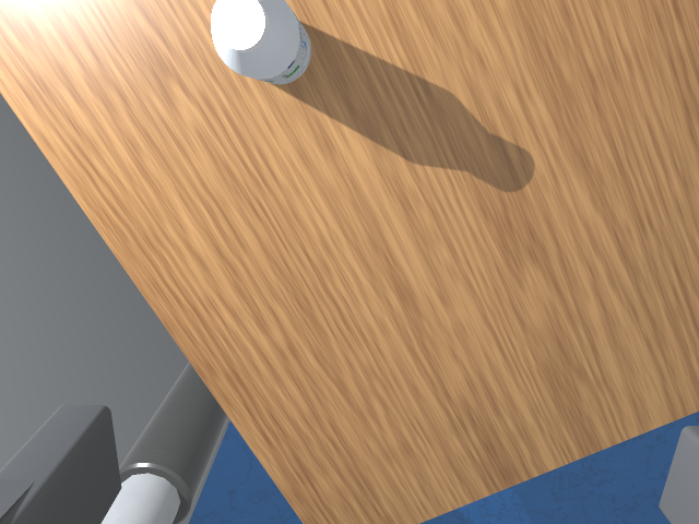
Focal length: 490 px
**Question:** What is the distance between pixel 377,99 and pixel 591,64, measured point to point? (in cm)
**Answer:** 18 cm

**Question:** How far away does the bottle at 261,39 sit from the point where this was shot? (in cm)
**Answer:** 28 cm

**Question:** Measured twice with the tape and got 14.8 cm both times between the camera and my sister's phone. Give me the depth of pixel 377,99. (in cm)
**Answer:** 42.3 cm

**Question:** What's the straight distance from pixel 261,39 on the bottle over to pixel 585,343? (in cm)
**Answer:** 40.9 cm

